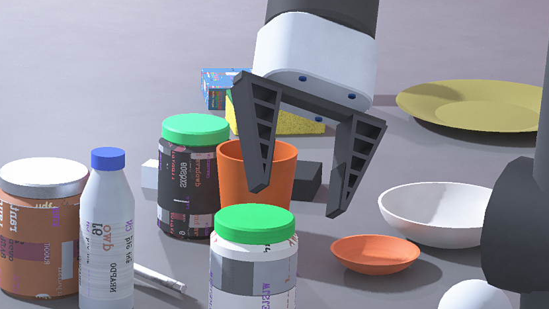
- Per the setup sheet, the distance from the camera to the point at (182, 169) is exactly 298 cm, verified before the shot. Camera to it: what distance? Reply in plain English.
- The answer is 298 cm.
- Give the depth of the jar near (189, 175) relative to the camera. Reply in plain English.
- That's 298 cm.
